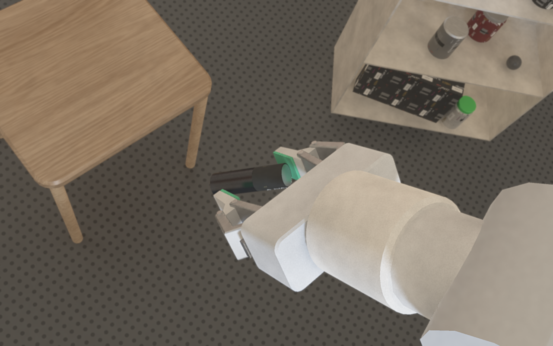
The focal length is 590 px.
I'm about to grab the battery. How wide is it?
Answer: Roughly 20 mm.
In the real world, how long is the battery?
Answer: Roughly 73 mm.
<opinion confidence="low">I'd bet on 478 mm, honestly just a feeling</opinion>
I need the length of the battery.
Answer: Roughly 73 mm.
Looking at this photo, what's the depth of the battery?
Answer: Roughly 493 mm.
